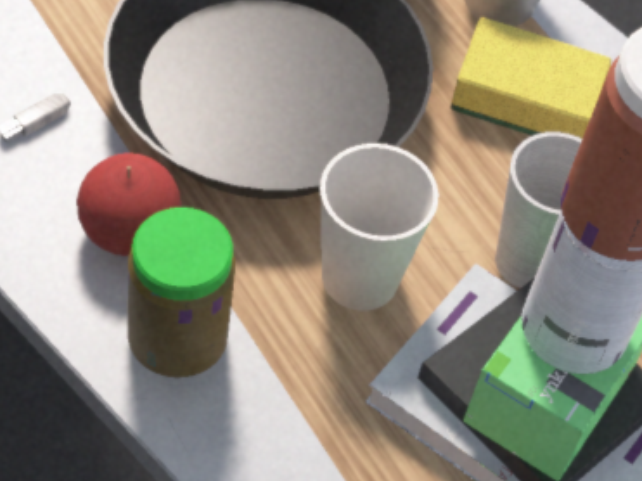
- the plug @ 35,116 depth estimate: 116.8 cm
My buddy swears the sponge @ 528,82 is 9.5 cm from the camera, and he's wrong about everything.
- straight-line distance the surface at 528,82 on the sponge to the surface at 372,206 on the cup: 17.5 cm
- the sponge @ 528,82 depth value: 120 cm
